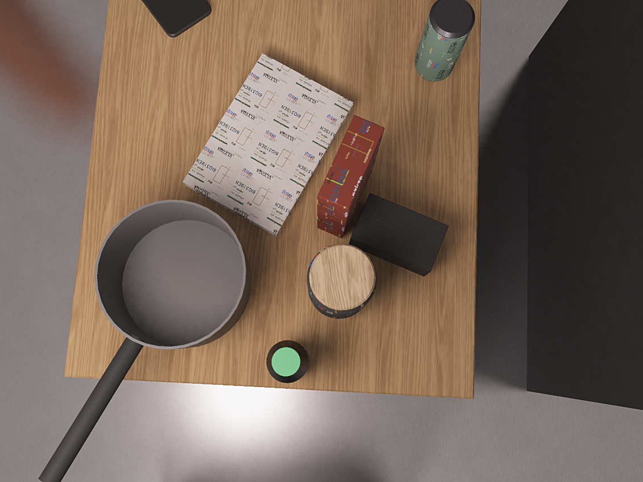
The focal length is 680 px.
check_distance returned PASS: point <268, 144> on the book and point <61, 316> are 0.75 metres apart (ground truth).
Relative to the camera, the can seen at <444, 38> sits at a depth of 0.64 metres.
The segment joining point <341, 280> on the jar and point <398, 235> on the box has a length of 0.1 metres.
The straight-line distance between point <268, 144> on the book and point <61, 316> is 0.75 metres.
